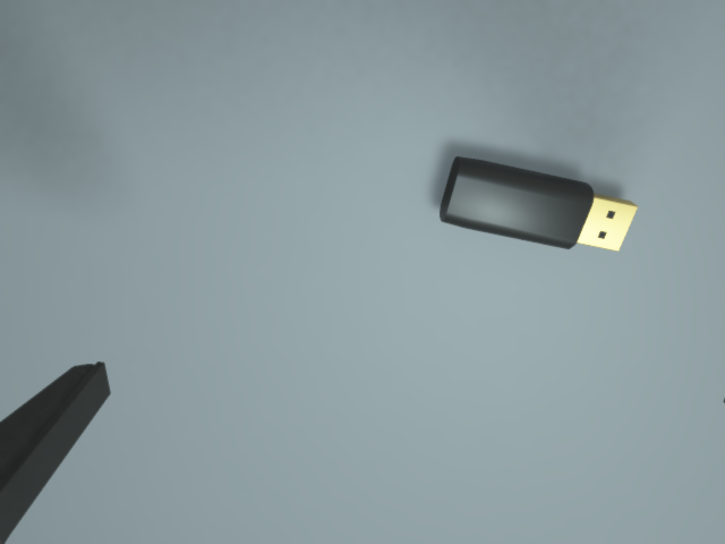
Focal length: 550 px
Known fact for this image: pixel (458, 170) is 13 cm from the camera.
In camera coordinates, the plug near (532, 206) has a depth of 13.2 cm.
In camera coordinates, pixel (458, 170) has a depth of 13 cm.
